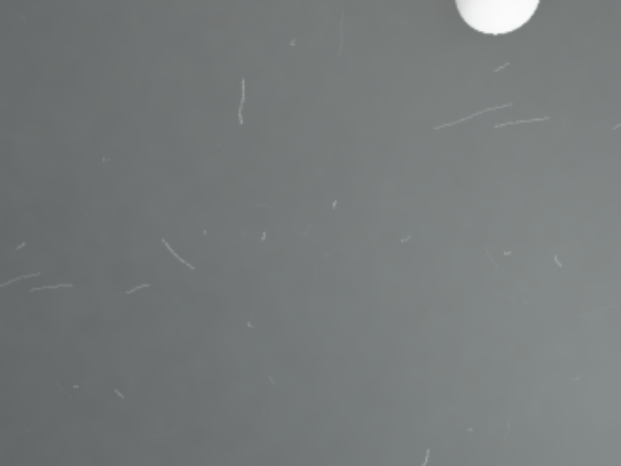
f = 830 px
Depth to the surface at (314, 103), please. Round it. 38 cm.
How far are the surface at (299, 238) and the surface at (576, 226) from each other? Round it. 14 cm.
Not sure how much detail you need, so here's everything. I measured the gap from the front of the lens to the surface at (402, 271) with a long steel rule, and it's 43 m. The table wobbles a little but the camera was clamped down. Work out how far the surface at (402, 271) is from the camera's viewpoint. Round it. Roughly 43 cm. The 43 m figure must have the wrong number or unit.
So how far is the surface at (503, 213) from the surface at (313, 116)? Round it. 11 cm.
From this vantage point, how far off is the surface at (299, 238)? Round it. 42 cm.
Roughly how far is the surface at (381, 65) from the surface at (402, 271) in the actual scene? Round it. 11 cm.
